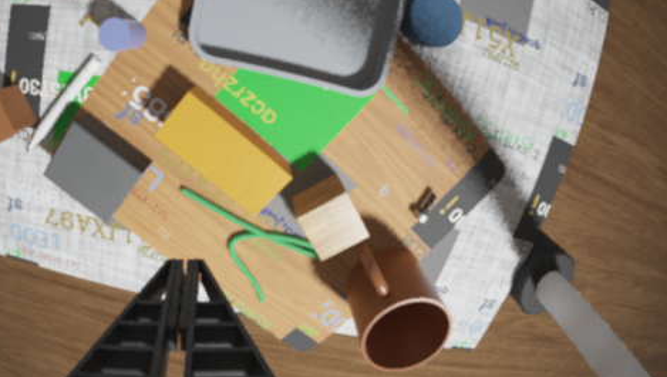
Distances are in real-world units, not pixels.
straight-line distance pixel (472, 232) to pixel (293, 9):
29 cm
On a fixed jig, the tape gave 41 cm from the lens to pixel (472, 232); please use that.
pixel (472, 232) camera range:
41 cm
